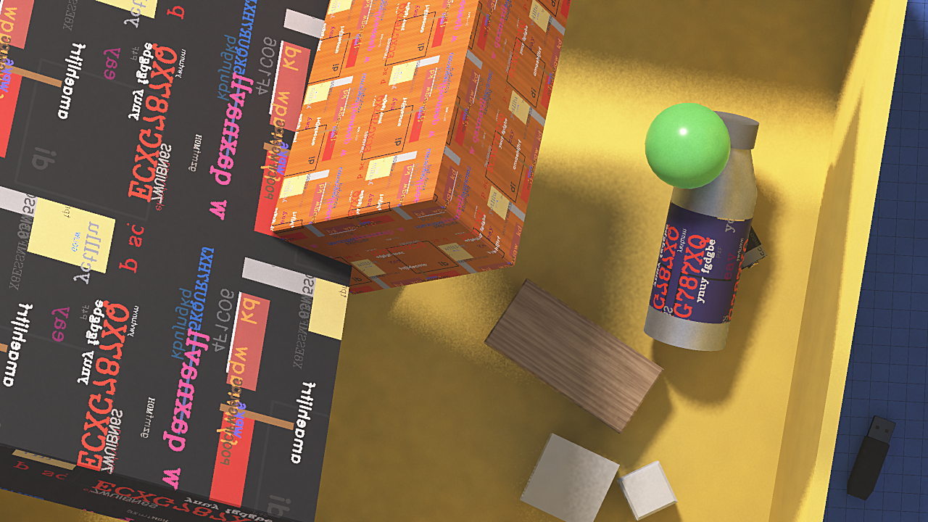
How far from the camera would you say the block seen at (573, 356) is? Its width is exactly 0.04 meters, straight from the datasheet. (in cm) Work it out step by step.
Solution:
Actual size ≈ 4.0 cm (given)
Edges: (551, 388), (595, 323)
Apparent size = √((595 - 551)² + (388 - 323)²) = 78 px
Focal length ≈ 2890 px
Distance from the camera = focal length × actual size / apparent size = 2890 × 4.0 / 78 = 148.2 cm
